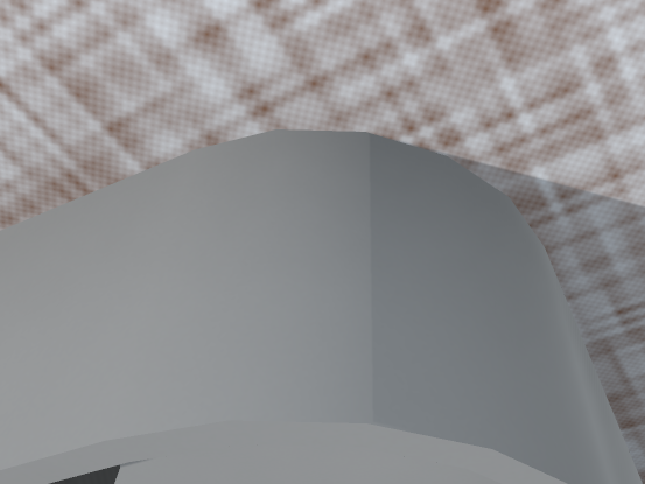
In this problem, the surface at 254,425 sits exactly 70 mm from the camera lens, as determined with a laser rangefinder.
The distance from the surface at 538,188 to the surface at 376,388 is 54 mm.
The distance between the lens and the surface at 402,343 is 78 mm.
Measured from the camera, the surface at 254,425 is 70 mm away.
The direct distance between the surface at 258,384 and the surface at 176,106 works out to 49 mm.
